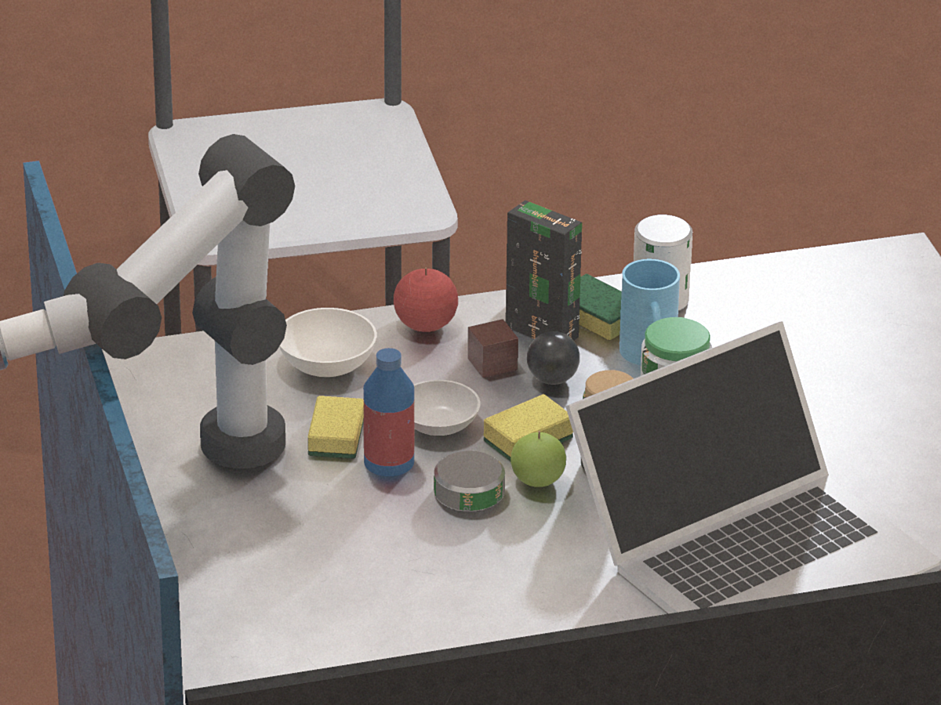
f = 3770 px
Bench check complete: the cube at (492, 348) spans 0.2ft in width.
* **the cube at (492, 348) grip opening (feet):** 0.2
